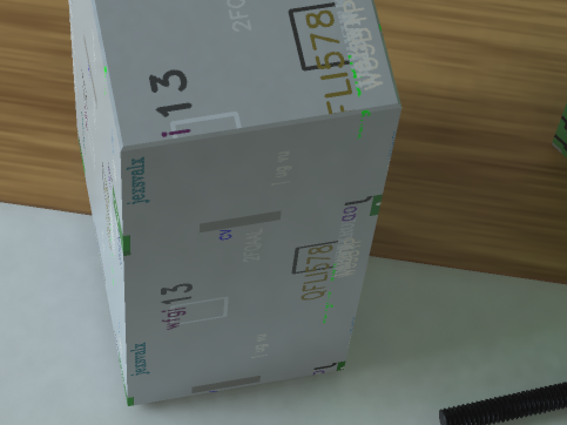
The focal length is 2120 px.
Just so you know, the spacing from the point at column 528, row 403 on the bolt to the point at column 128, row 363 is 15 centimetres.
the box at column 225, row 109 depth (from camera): 60 centimetres
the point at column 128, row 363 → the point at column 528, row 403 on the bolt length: 15 centimetres
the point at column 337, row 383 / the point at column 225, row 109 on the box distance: 21 centimetres
